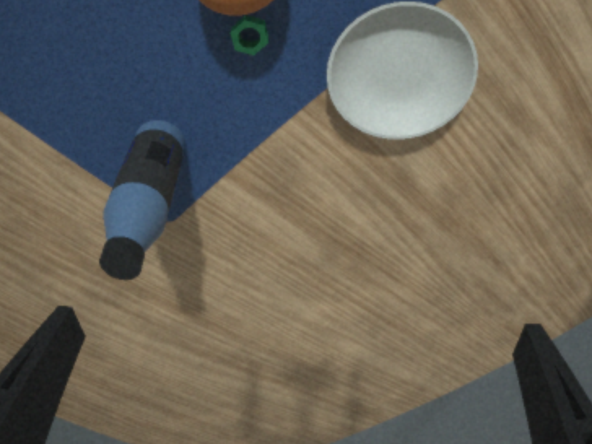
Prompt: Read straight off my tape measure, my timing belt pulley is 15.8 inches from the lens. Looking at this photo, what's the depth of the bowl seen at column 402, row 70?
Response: 14.6 inches

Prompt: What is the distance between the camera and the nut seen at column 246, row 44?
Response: 13.8 inches

